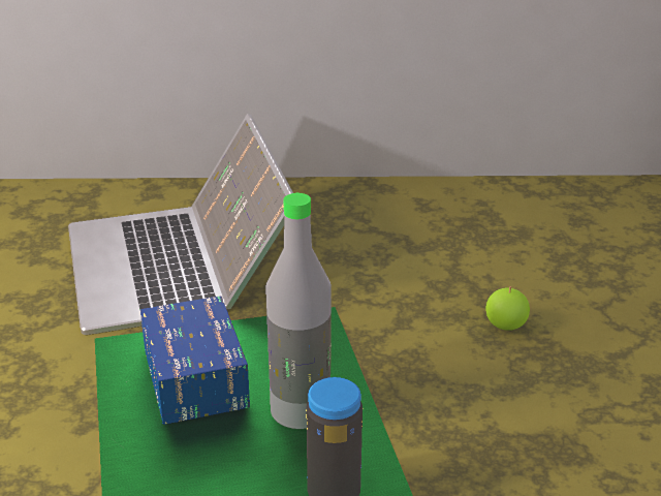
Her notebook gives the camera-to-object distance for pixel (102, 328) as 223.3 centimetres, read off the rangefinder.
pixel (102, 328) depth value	223.3 centimetres
